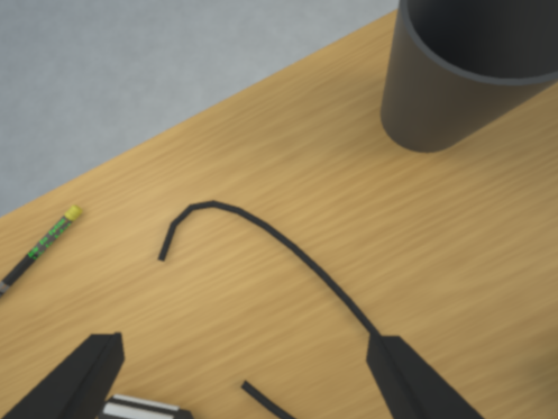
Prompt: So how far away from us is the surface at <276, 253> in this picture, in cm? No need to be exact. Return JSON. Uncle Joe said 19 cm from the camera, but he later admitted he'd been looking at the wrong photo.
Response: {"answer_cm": 23}

